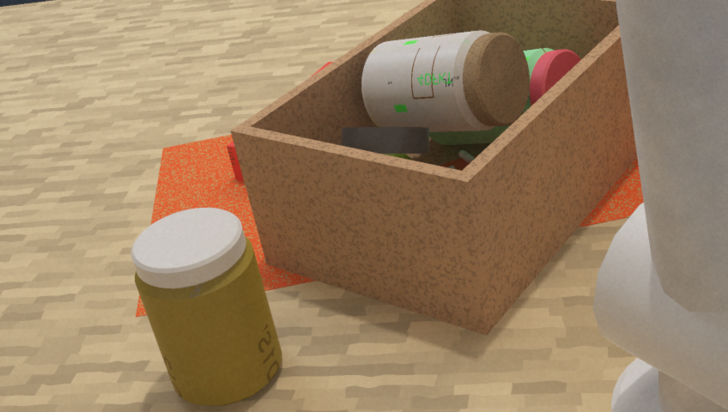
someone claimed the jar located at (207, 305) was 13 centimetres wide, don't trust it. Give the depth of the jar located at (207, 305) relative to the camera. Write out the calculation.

Physical span ≈ 7.3 cm
Endpoints: (151, 327), (262, 287)
Apparent span = √((262 − 151)² + (327 − 287)²) = 118 px
Focal length ≈ 930 px
Depth = focal length × physical span ÷ apparent span = 930 × 7.3 ÷ 118 = 57.5 cm
